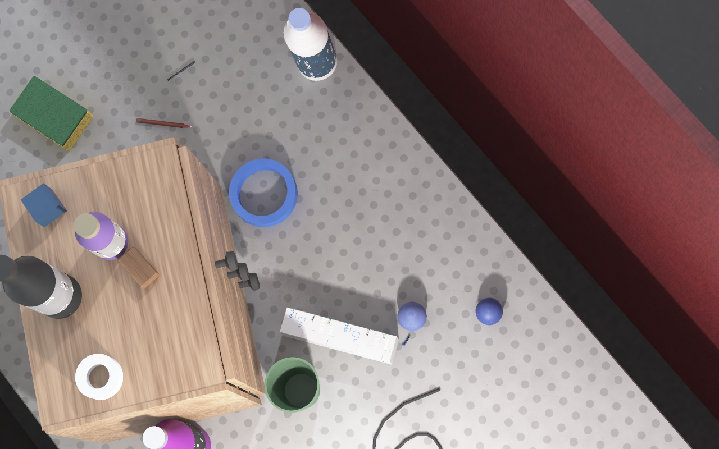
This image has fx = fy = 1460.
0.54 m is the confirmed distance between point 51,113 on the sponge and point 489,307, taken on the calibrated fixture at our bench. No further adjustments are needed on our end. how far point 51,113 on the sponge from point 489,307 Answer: 0.54 m
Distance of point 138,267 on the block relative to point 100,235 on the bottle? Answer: 0.07 m
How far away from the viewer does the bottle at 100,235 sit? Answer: 1.36 m
